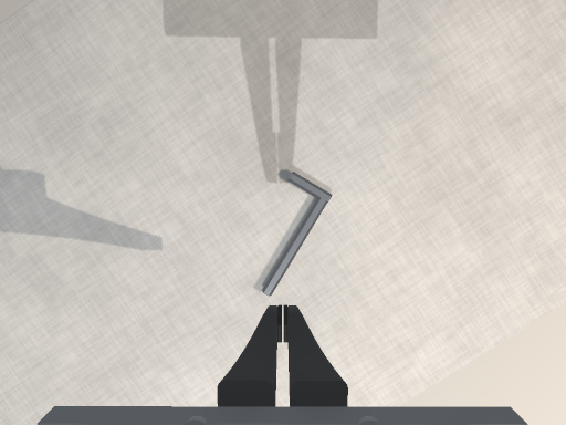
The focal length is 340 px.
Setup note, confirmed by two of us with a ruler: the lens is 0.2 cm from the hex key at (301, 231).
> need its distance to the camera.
About 0.204 m, going by the photo. Is 0.2 cm a typo?
